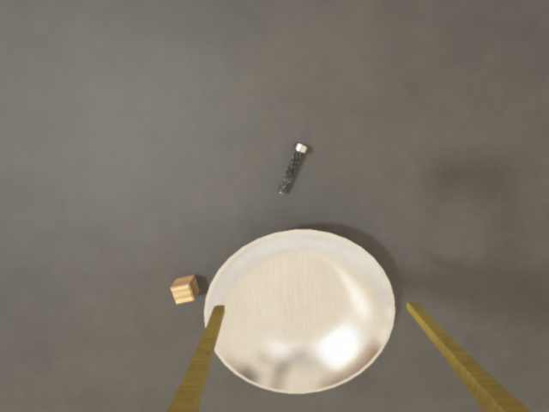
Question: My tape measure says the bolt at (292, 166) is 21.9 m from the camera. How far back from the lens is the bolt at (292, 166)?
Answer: About 21.9 centimetres, going by the photo. Is 21.9 m a typo?

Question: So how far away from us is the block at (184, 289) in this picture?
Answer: 23.8 centimetres from the camera.

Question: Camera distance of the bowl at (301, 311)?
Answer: Roughly 26.2 centimetres from the viewpoint.

